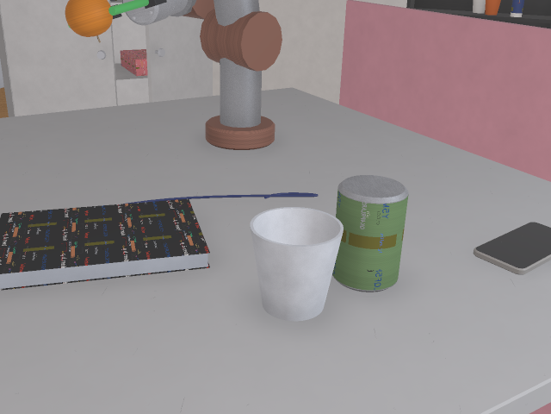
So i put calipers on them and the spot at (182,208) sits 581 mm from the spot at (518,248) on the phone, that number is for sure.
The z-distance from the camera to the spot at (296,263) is 783 mm.
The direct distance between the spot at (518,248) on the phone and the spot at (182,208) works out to 581 mm.
